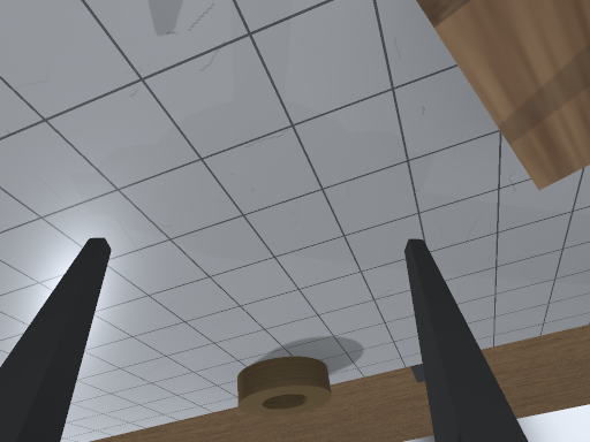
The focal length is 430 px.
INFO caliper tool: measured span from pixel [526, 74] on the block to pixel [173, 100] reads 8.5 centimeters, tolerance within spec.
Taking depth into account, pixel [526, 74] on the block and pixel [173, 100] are 8.5 centimeters apart.
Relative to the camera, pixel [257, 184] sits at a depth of 14.3 centimeters.
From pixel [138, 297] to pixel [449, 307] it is 13.8 centimeters.
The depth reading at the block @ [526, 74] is 9.1 centimeters.
